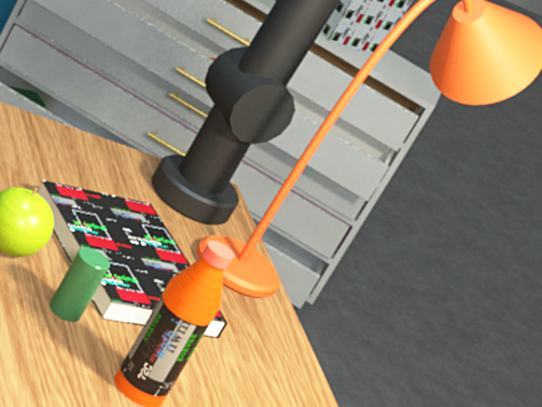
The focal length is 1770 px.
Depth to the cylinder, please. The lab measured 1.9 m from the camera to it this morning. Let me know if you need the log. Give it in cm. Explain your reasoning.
Distance = 190.0 cm (as stated)
Answer: 190.0 cm
